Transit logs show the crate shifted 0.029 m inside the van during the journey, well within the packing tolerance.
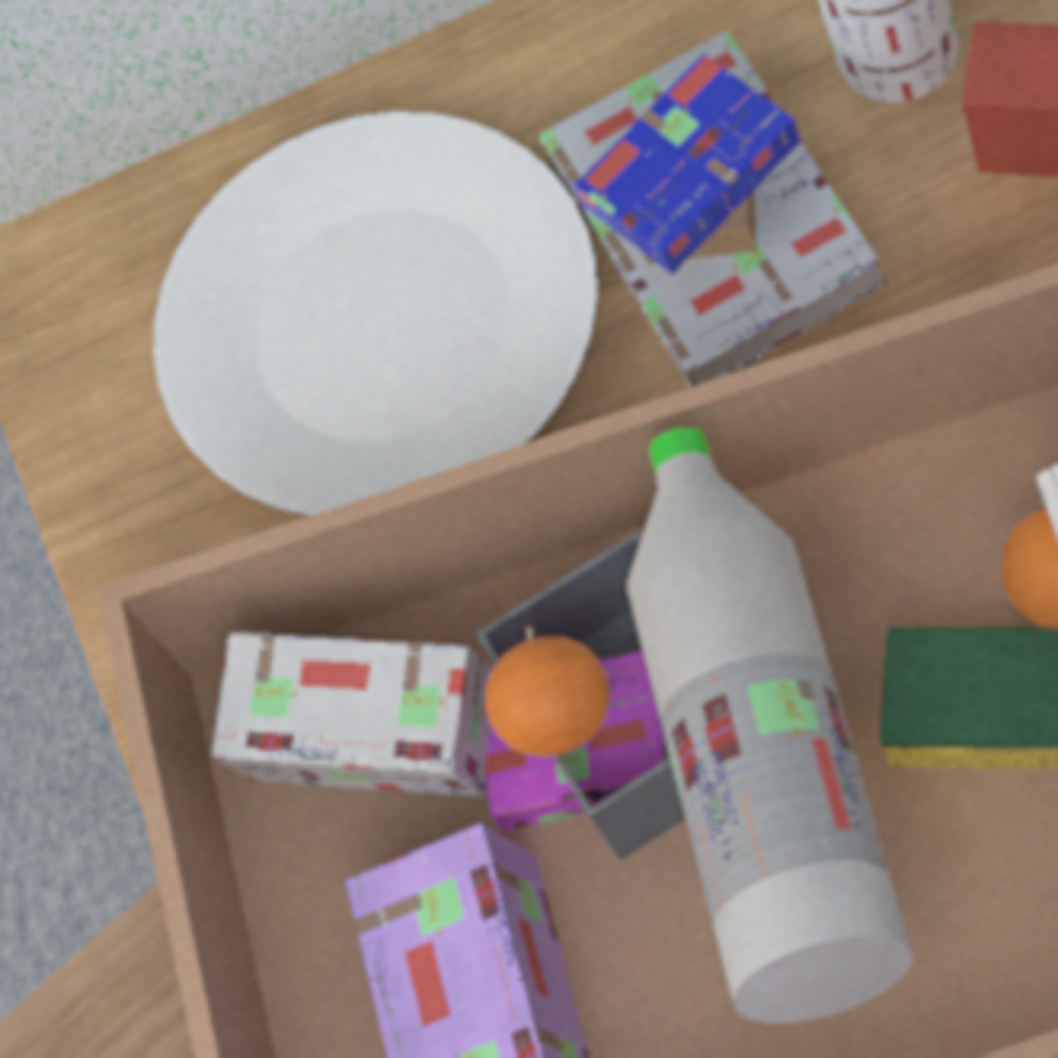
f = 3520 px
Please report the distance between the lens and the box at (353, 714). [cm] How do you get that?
Real span ≈ 7.4 cm
Endpoints: (348, 784), (357, 640)
Span in the image = √((357 − 348)² + (784 − 640)²) = 144 px
Depth = focal length × real span / span in the image = 3520 × 7.4 / 144 = 180.9 cm
